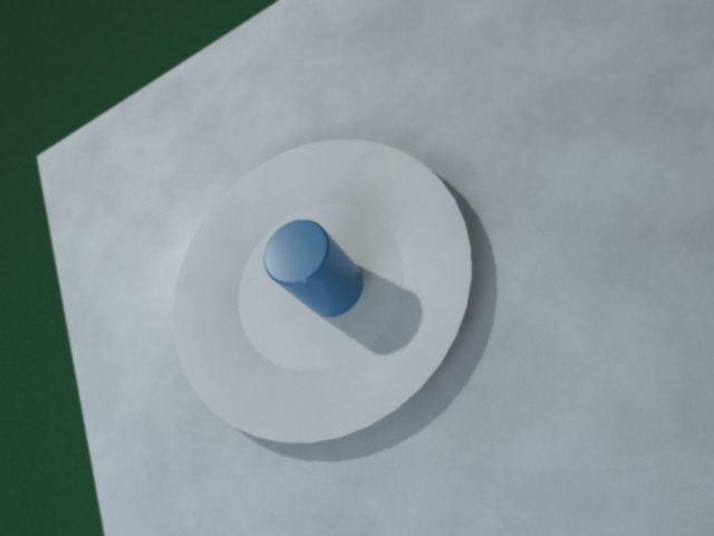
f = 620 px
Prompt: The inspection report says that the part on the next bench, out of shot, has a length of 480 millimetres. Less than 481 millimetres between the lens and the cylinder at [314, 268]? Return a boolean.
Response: true

